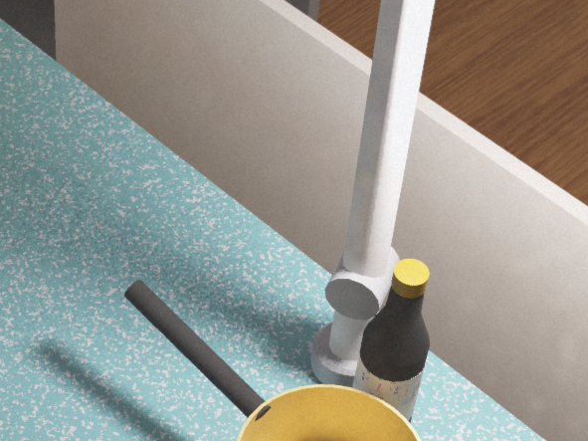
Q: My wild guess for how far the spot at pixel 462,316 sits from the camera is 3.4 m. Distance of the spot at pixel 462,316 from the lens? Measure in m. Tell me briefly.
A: It's about 1.8 m away.
